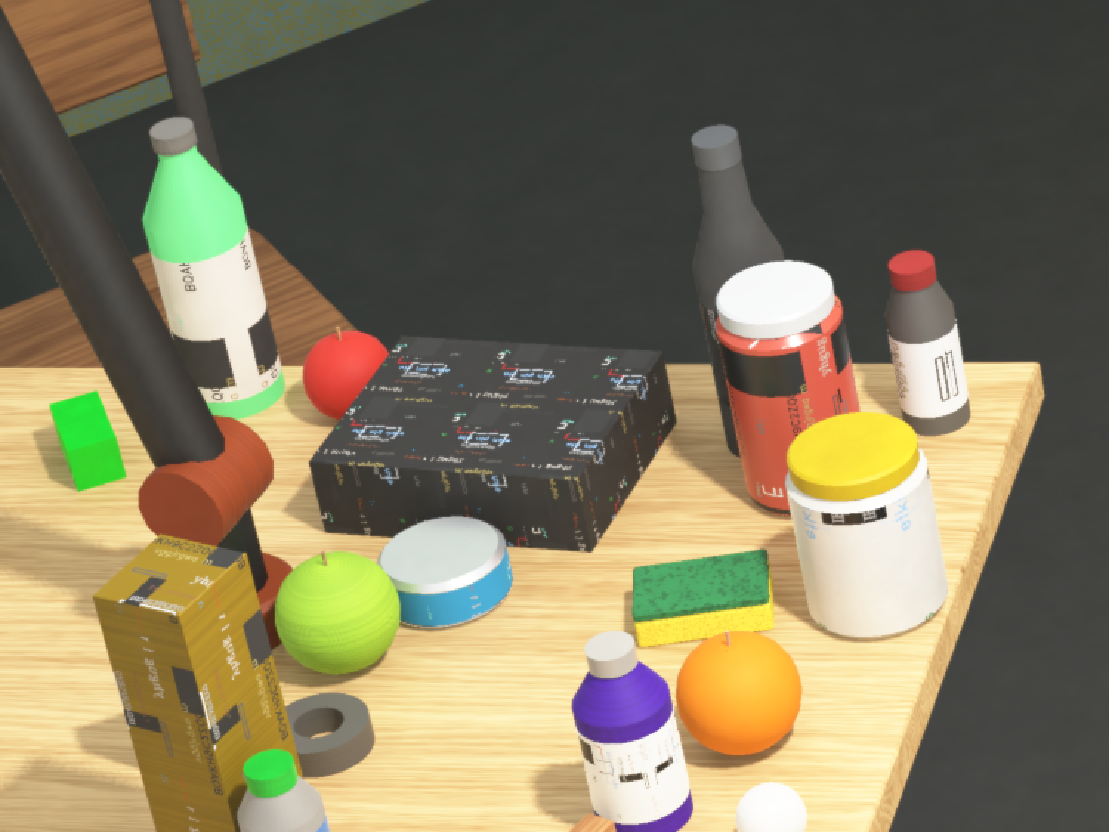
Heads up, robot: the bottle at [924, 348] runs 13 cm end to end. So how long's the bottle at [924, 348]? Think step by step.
True span = 13.0 cm (given)
There's nothing to calculate: the length is 13.0 cm.
